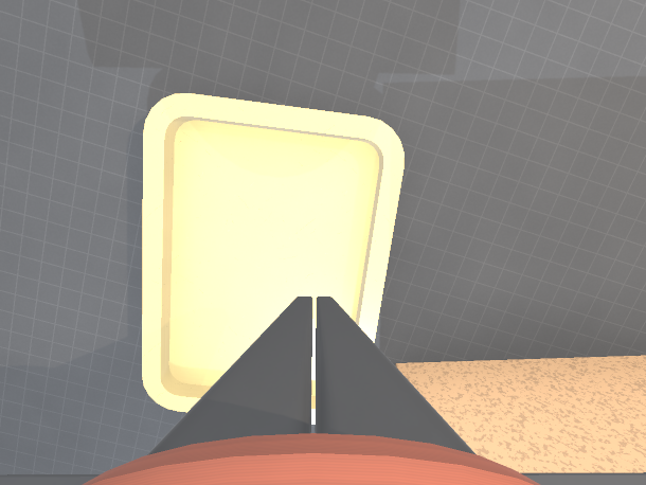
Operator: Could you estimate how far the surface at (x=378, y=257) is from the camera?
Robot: 0.127 meters
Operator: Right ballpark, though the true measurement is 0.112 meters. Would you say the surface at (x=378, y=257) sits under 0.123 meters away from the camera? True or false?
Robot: True
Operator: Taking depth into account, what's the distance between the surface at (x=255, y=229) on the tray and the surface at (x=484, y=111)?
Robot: 0.09 meters
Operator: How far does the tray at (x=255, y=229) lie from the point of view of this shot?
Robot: 0.117 meters
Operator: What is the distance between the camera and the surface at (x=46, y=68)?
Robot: 0.107 meters
